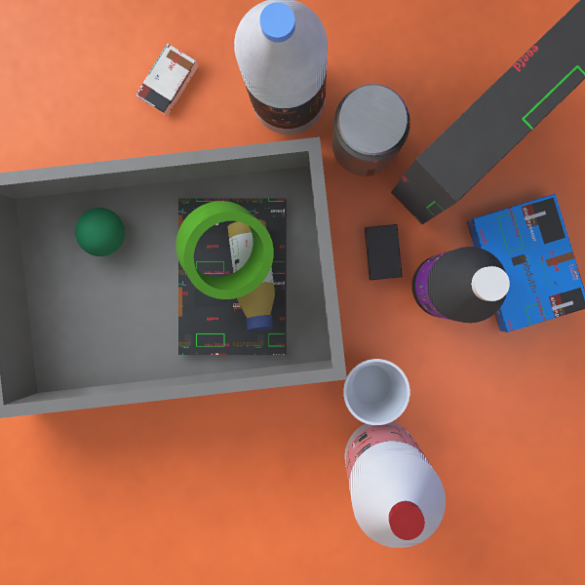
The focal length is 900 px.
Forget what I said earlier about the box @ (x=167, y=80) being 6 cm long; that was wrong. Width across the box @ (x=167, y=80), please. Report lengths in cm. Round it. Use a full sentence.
In reality, the box @ (x=167, y=80) is 4 cm wide.
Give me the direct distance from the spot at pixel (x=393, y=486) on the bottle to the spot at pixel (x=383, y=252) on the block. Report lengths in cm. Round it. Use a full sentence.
The Euclidean distance from the spot at pixel (x=393, y=486) on the bottle to the spot at pixel (x=383, y=252) on the block measures 33 cm.
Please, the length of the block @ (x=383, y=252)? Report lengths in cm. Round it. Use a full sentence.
Along its longest axis, the block @ (x=383, y=252) measures 6 cm.
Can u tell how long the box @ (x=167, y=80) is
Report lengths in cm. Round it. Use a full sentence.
Along its longest axis, the box @ (x=167, y=80) measures 7 cm.
